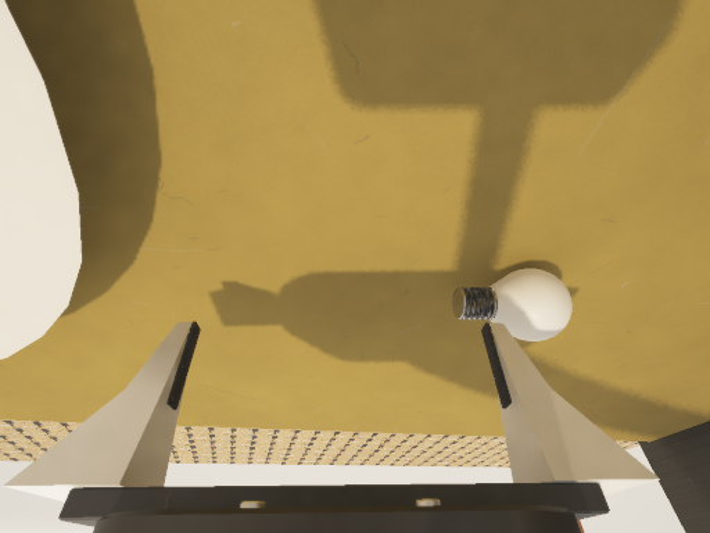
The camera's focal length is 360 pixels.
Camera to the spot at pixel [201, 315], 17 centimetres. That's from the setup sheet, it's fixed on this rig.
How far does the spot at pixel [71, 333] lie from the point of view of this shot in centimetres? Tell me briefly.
The range from the camera to the spot at pixel [71, 333] is 18 centimetres.
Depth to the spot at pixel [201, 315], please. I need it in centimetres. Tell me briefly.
Relative to the camera, the spot at pixel [201, 315] sits at a depth of 17 centimetres.
